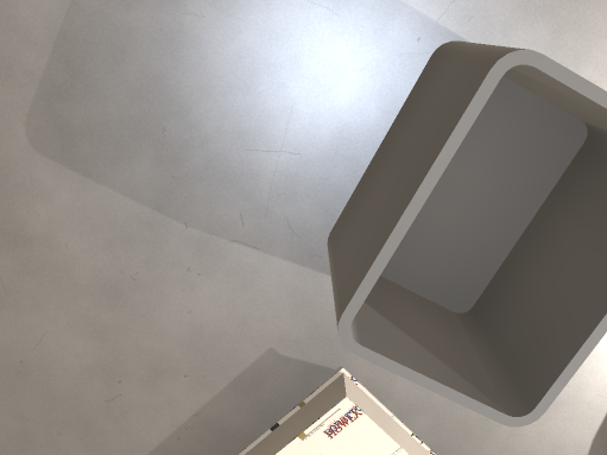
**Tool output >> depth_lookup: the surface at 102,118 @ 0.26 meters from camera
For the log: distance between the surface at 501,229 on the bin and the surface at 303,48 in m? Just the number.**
0.113

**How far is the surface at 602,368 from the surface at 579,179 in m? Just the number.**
0.102

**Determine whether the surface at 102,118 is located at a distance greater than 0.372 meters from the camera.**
No

